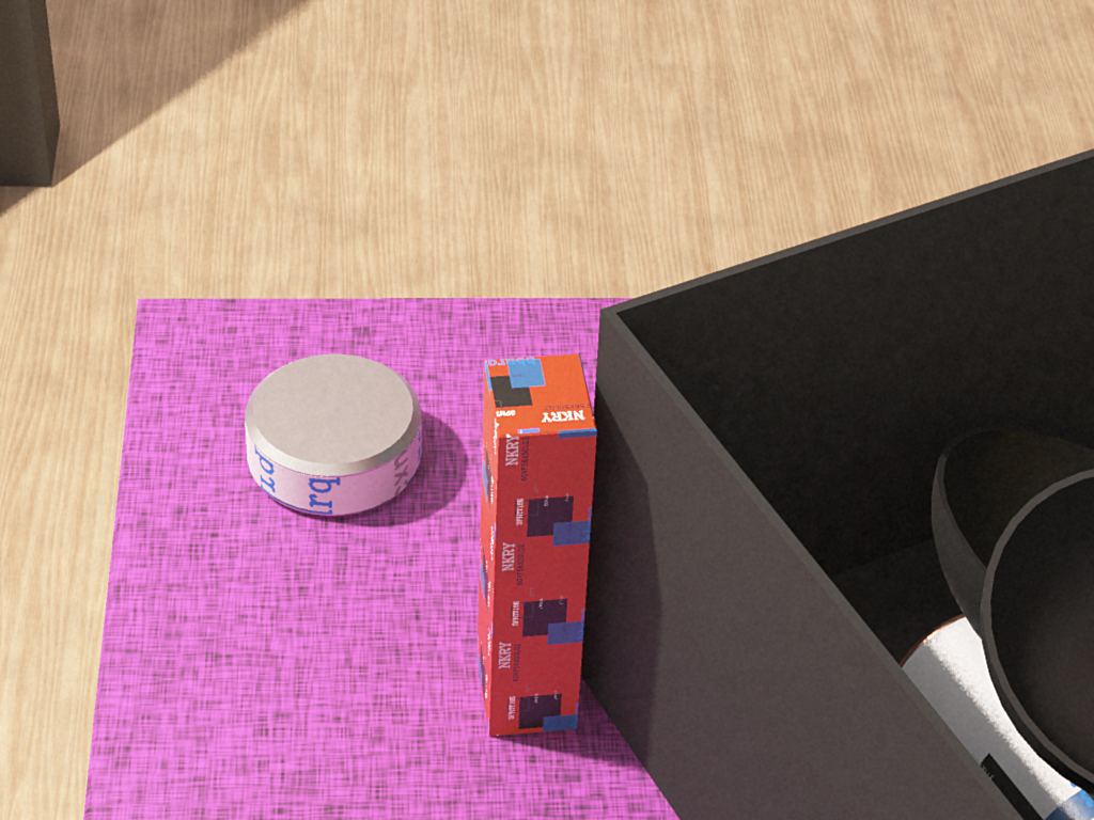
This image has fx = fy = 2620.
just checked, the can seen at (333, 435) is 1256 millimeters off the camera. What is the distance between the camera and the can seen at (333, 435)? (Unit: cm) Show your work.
Depth ≈ 125.6 cm (as stated)
So the depth is 125.6 cm.
